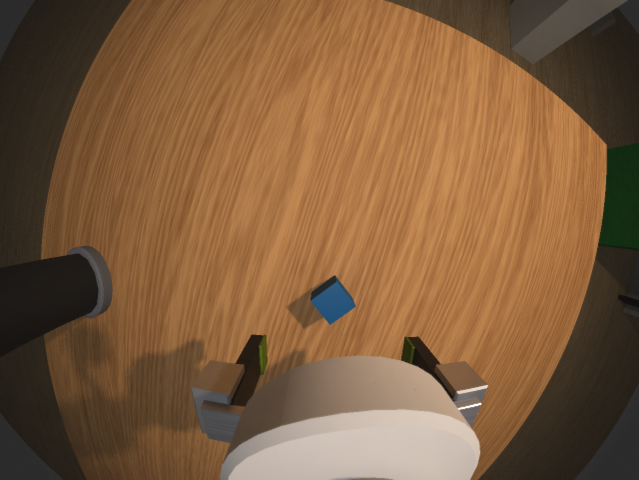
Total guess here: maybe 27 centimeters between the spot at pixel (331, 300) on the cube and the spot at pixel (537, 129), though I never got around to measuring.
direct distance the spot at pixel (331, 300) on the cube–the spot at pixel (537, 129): 33 centimeters.
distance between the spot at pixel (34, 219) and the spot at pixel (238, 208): 196 centimeters.
